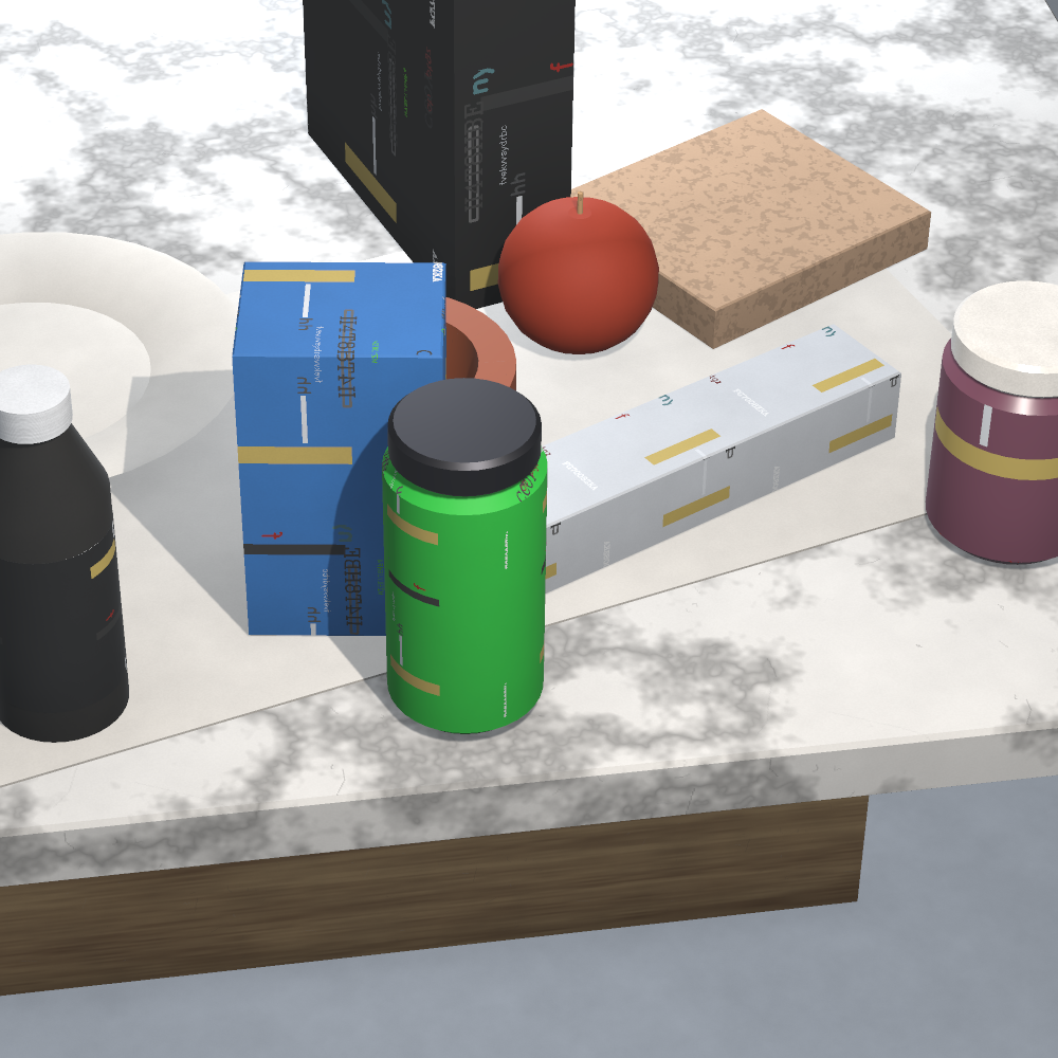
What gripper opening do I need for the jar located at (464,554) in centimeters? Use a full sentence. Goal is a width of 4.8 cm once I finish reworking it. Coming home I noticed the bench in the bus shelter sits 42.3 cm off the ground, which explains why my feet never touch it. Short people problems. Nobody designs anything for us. Width-wise, the jar located at (464,554) comes in at 5.9 cm.
